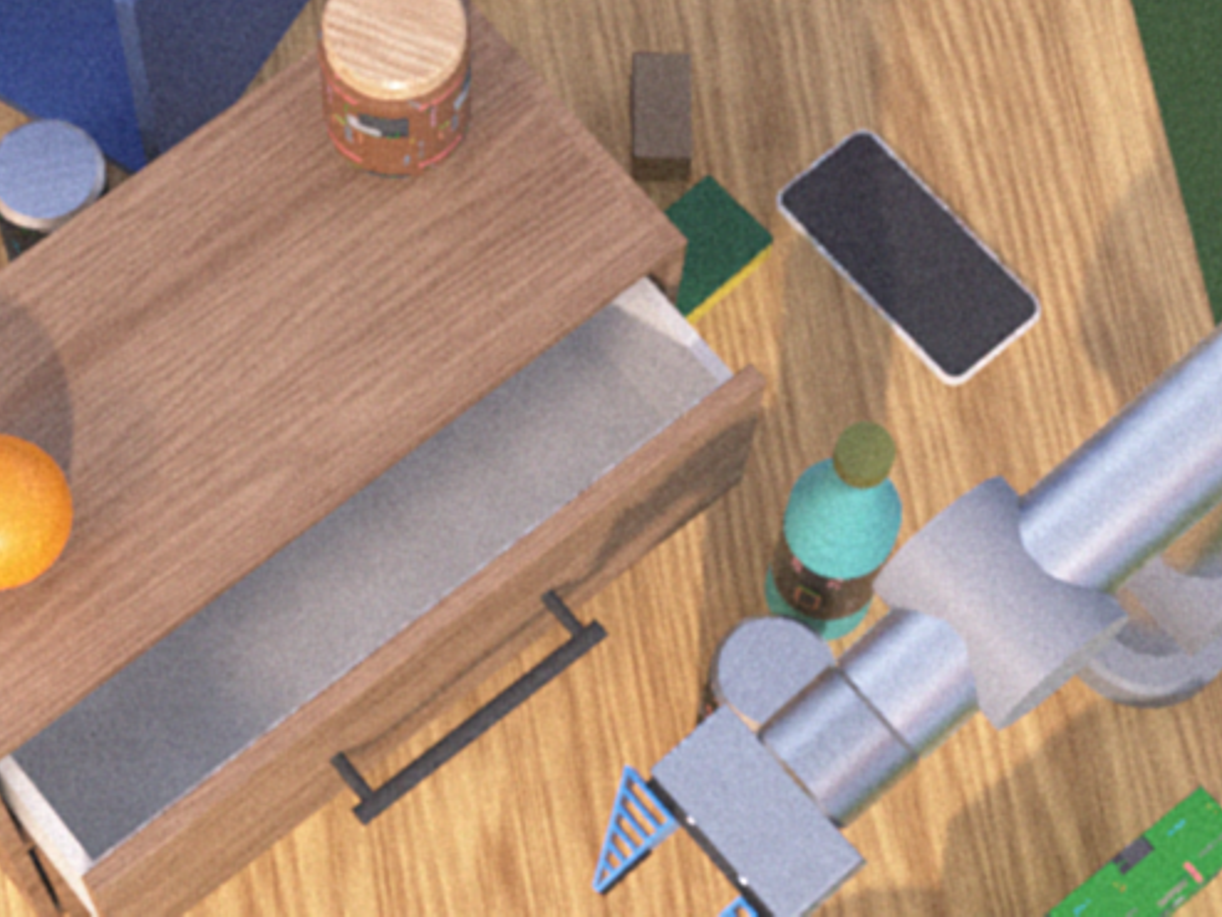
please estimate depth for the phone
It's roughly 1.95 meters from the lens.
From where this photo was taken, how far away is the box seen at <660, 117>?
Around 1.96 meters.
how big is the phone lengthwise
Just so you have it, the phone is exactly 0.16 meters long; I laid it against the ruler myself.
It's 0.16 meters long.
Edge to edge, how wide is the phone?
0.08 meters wide.
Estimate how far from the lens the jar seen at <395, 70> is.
That's 1.58 meters.
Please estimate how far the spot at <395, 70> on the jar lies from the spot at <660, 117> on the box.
Straight line: 0.46 meters.
